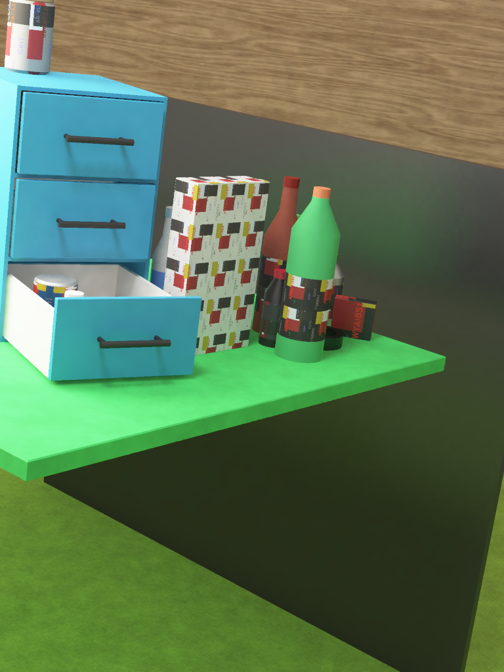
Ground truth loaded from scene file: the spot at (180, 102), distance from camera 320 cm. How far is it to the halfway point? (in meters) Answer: 1.6
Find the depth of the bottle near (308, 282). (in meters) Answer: 2.2
